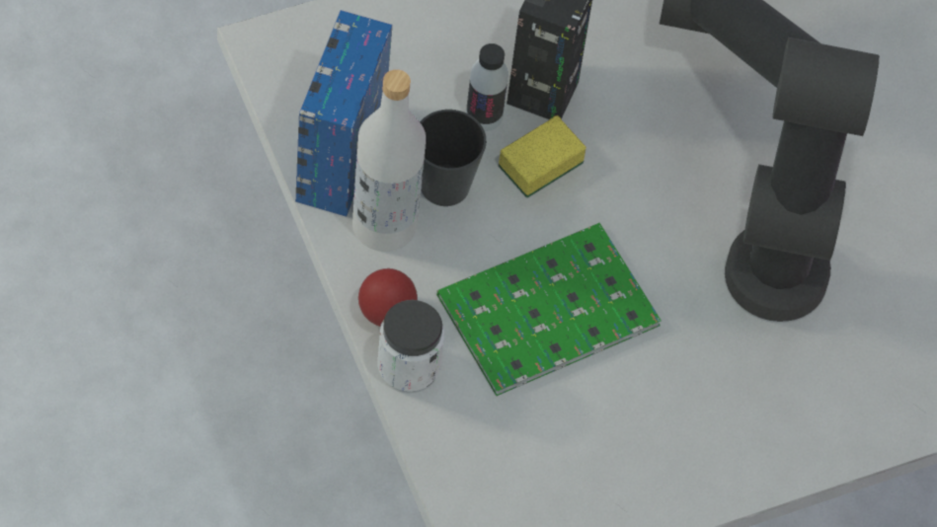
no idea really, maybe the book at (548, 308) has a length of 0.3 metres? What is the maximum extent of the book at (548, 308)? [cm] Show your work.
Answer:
Depth ≈ 369.6 cm
Edge pixels: (465, 343), (631, 272)
Size in the image = √((631 − 465)² + (343 − 272)²) = 181 px
Focal length ≈ 3200 px
True size = depth × size in the image ÷ focal length = 369.6 × 181 ÷ 3200 = 20.9 cm
